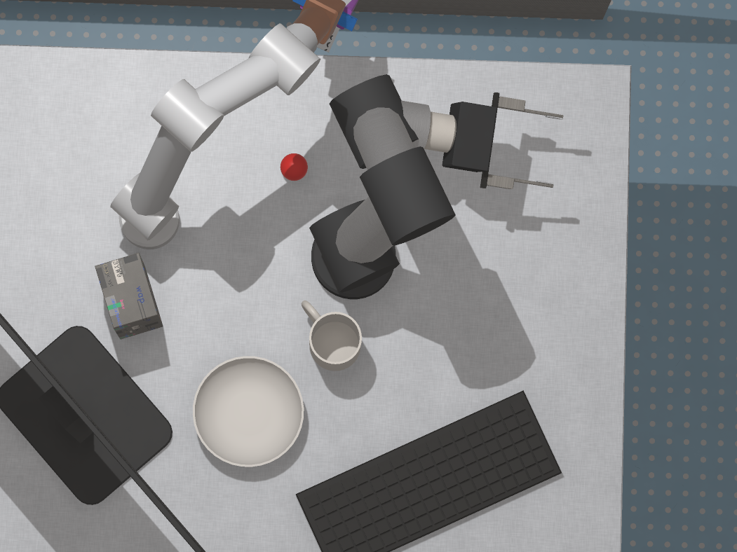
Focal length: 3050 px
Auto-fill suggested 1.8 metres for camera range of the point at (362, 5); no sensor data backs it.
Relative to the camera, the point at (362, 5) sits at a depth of 5.01 metres.
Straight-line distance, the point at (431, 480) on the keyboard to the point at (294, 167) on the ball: 0.49 metres.
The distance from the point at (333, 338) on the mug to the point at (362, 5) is 0.83 metres.
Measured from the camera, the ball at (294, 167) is 4.37 metres away.
